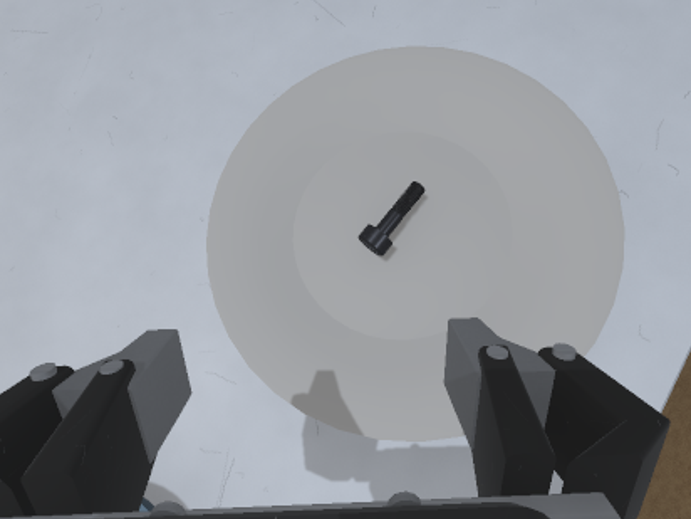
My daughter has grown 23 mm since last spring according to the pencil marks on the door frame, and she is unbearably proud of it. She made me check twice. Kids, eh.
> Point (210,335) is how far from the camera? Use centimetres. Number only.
23.7
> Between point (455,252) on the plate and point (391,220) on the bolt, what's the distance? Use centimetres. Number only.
4.3
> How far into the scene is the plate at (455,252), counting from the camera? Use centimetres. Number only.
21.7
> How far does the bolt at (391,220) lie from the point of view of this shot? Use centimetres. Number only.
21.4
